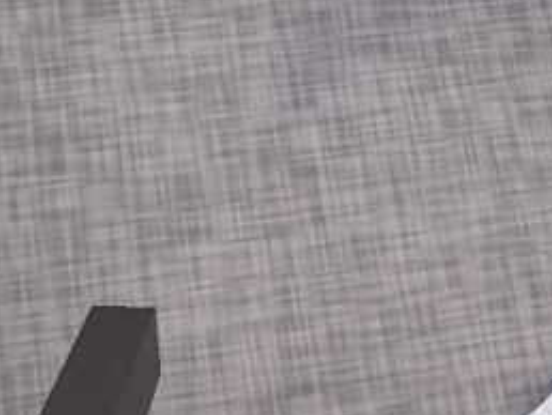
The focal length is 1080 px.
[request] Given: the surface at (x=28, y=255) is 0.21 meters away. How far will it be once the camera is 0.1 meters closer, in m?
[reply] 0.11 meters
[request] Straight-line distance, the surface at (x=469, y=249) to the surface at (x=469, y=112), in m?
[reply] about 0.03 meters
